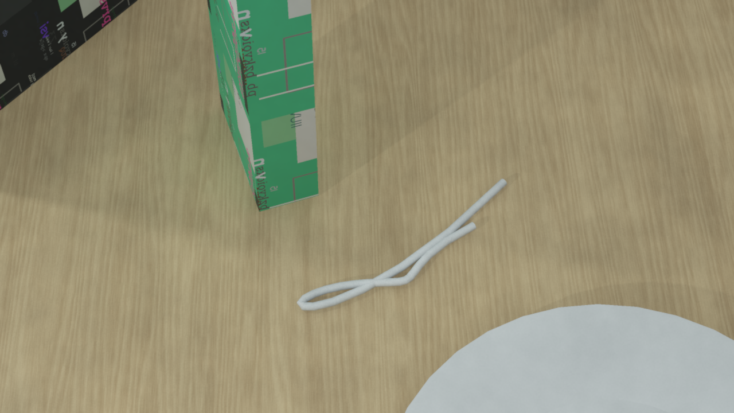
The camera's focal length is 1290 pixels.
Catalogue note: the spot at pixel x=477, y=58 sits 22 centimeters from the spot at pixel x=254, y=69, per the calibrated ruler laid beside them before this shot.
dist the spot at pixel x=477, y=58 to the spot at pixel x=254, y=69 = 22 centimeters
